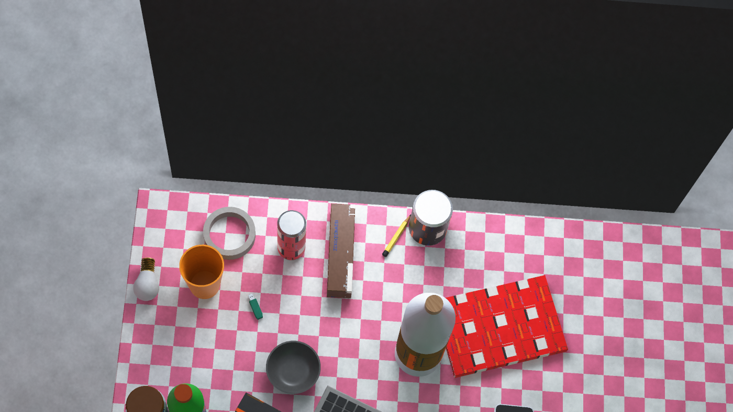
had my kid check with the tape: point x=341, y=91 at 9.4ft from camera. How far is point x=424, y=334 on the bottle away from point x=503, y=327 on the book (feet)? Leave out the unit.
0.9

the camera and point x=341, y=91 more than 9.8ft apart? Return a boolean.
false

